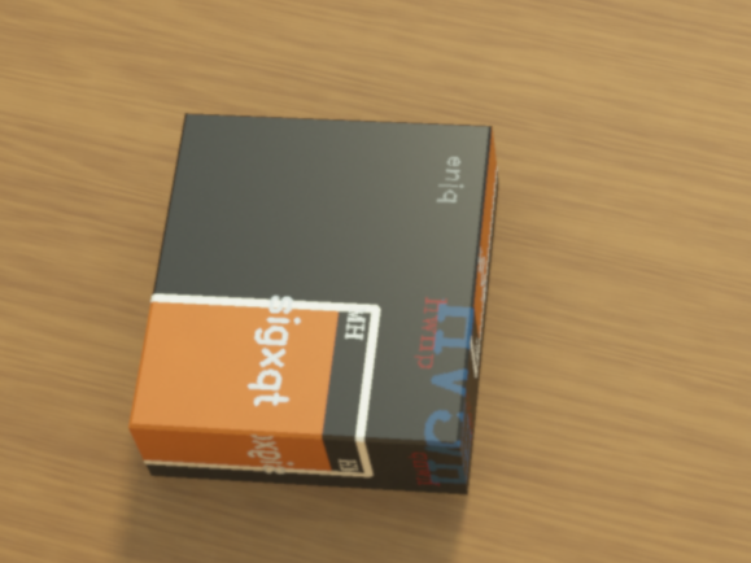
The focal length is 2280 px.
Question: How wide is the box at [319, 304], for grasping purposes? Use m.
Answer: approx. 0.074 metres

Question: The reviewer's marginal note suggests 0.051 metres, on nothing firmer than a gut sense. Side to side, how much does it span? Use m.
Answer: approx. 0.074 metres

